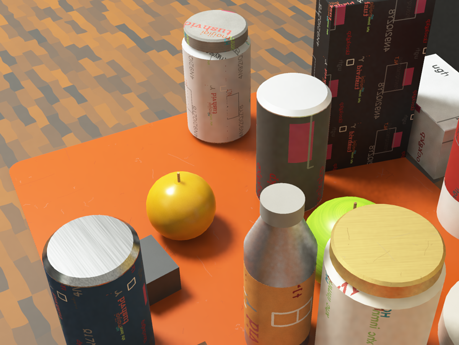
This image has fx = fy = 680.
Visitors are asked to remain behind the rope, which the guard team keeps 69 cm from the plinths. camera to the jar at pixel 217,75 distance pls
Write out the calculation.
Physical span ≈ 6.8 cm
Endpoints: (184, 76), (250, 76)
Span in the image = 250 − 184 = 66 px
Depth = focal length × physical span ÷ span in the image = 680 × 6.8 ÷ 66 = 70.1 cm
